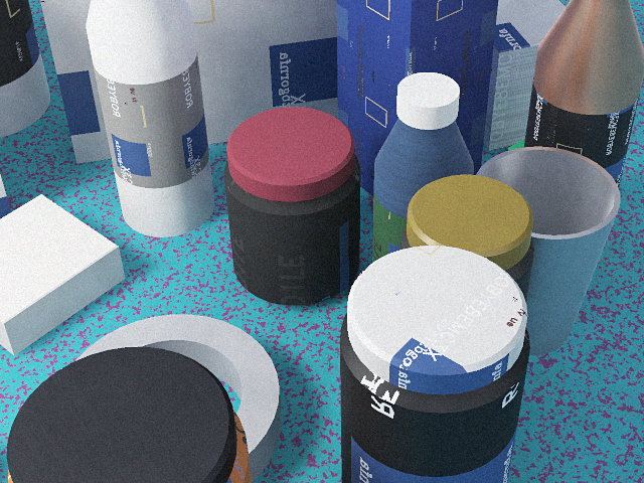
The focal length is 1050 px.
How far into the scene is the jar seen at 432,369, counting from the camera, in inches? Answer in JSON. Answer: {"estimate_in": 15.1}
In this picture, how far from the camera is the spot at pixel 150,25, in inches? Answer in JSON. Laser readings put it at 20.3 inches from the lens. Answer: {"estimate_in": 20.3}
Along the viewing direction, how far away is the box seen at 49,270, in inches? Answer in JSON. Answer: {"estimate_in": 21.6}
